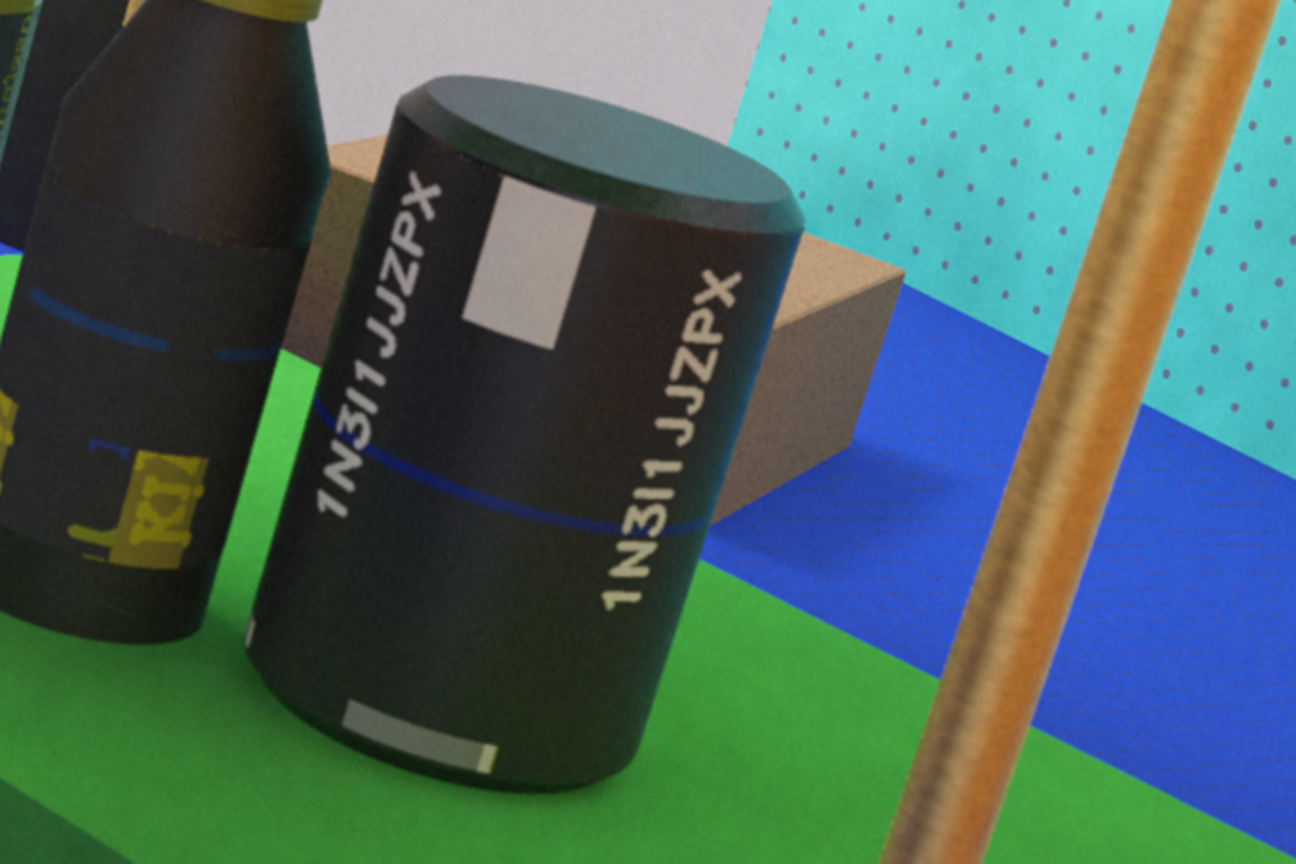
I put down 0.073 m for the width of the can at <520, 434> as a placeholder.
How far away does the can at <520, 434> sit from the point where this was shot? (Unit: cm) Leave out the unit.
56.8
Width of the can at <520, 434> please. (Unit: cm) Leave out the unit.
7.2
